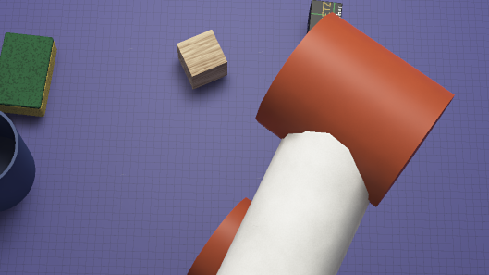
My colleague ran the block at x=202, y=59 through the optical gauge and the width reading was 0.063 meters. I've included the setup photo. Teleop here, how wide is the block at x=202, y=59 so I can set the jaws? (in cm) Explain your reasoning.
Real span = 6.3 cm (your figure)
Answer: 6.3 cm
